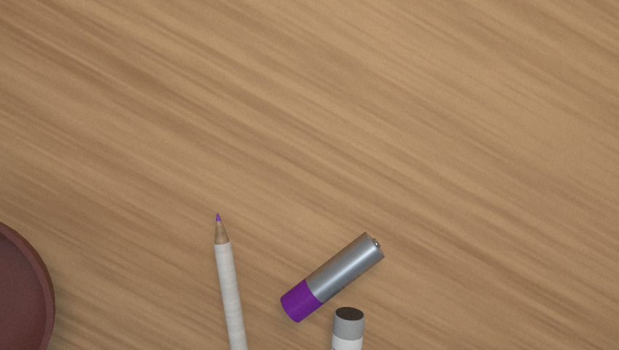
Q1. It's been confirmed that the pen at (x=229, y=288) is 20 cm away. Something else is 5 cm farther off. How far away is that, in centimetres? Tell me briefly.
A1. That would be 25 cm.

